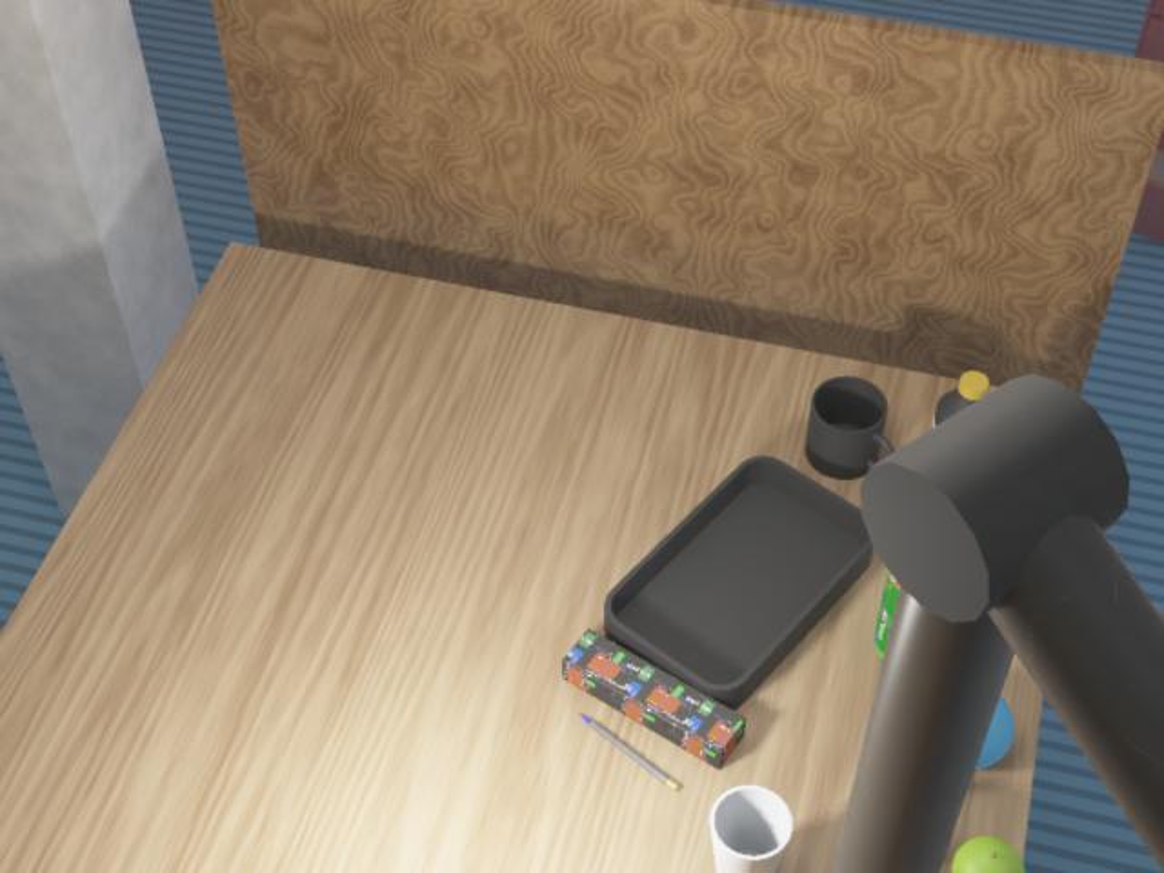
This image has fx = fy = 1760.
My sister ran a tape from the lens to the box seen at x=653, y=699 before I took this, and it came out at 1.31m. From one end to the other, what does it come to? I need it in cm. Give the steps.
Distance from the camera = 131.0 cm (from the question)
Opposite edges: (569, 651), (735, 745)
Size in the image = sqrt((735 - 569)^2 + (745 - 651)^2) = 191 px
Real size = distance from the camera * size in the image / focal length = 131.0 * 191 / 1760 = 14.2 cm
